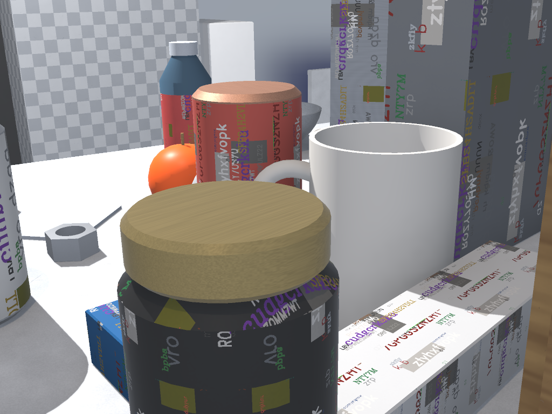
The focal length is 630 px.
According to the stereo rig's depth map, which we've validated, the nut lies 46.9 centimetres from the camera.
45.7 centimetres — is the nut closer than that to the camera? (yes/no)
no
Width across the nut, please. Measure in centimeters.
3.7 centimetres
